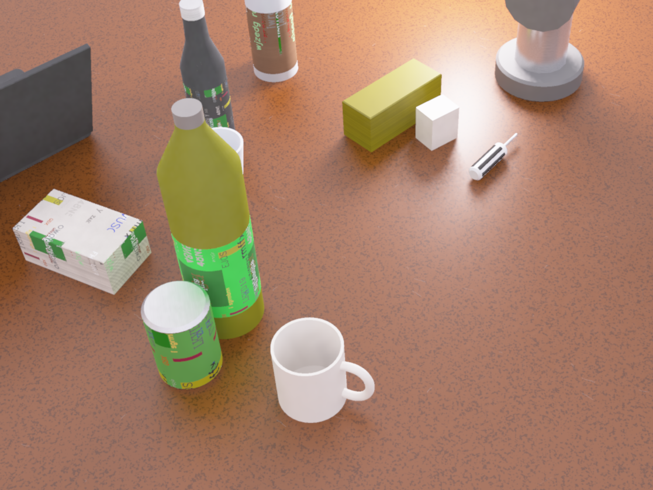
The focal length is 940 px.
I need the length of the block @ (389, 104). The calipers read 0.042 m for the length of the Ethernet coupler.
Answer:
Looks like 0.165 m.
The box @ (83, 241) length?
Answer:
Around 0.156 m, longest side.
